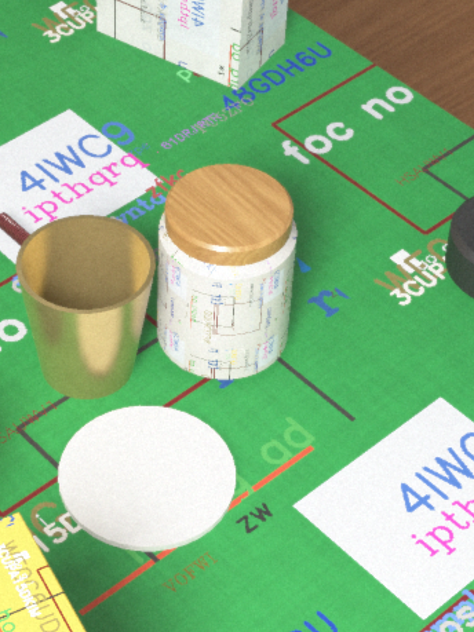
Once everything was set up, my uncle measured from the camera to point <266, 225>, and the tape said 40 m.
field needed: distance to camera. That 40 m doesn't fit this picture. I'd estimate 39.7 inches.
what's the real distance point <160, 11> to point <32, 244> 11.2 inches.
